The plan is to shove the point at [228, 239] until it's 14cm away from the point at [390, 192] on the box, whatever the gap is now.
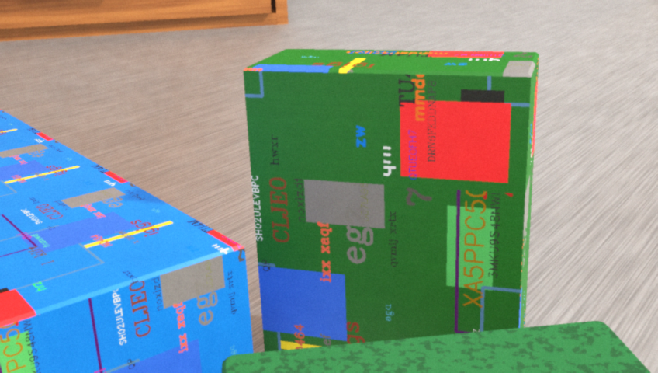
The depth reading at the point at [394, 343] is 17.1cm.
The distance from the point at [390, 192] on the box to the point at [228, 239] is 4.4cm.
